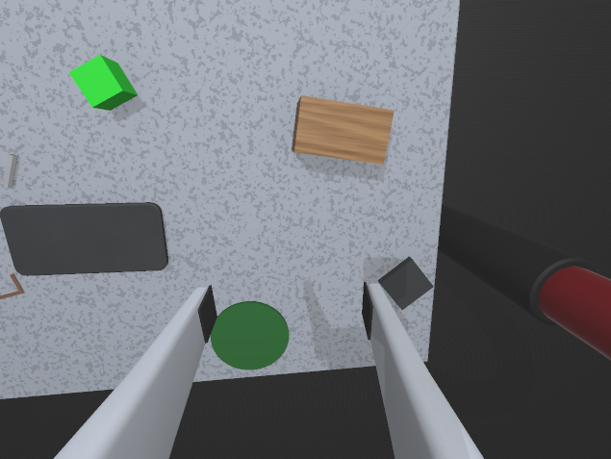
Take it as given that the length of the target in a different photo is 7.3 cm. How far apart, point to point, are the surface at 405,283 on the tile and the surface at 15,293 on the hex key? 42.8 cm.
